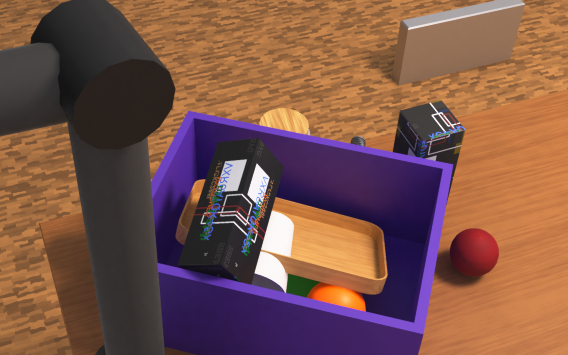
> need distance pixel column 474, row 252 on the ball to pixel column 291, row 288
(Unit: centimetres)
27.3 cm.
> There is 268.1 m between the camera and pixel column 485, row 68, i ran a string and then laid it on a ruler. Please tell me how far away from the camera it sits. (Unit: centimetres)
About 268.1 cm, going by the photo. Is 268.1 m a typo?
